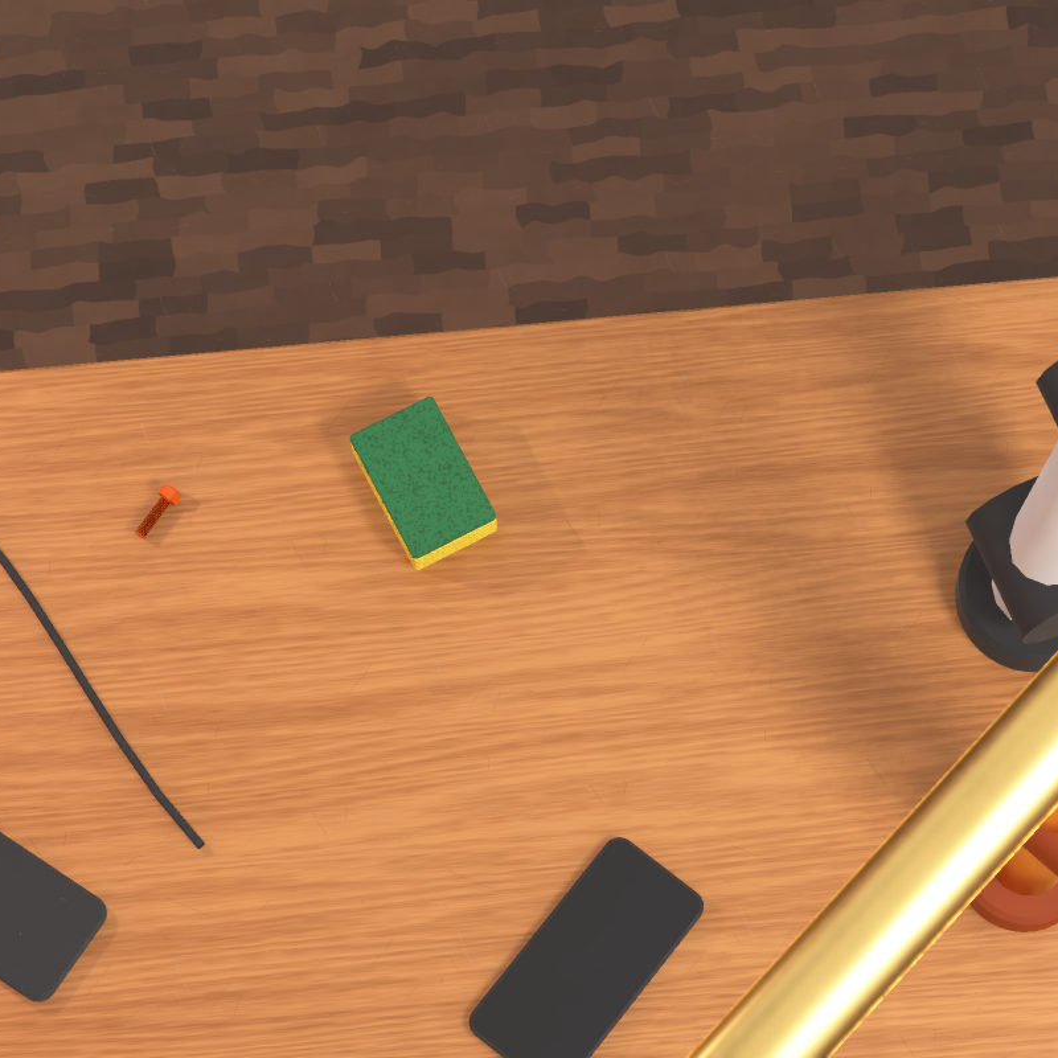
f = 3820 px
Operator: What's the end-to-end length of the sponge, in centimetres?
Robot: 10 centimetres
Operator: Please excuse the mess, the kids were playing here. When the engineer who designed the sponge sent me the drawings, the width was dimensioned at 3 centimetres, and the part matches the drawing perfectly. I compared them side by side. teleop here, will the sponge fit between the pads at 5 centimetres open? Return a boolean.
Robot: True
